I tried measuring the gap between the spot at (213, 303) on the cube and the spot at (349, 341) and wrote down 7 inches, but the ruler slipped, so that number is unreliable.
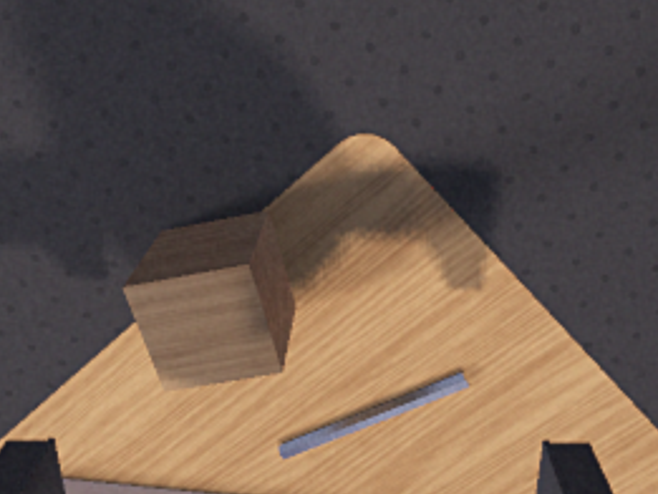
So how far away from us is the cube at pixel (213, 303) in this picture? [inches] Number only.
7.3

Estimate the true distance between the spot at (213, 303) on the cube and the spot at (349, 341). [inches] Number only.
2.4

